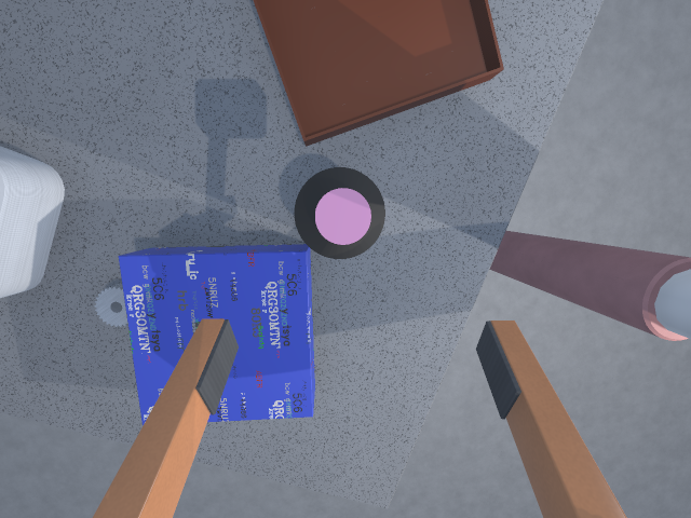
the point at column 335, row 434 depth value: 35.2 centimetres
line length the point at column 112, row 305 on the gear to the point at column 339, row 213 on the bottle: 26.1 centimetres
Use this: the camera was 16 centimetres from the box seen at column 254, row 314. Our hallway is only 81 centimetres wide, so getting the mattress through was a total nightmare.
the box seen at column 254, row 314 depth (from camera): 16 centimetres
